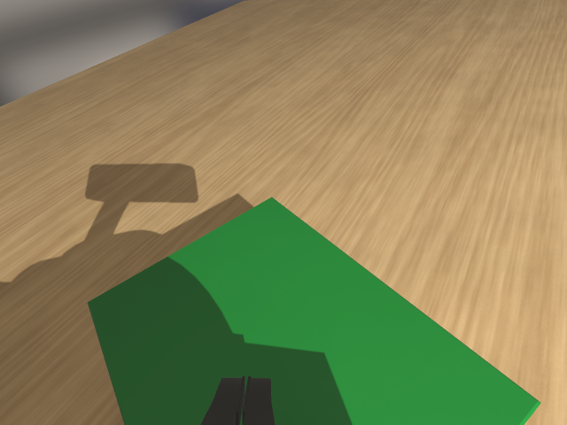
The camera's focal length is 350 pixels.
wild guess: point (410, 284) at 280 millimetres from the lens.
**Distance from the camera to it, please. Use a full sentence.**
The distance between the lens and point (410, 284) is 208 millimetres.

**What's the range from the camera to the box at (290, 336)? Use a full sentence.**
Seen from the camera, the box at (290, 336) lies at a depth of 134 millimetres.

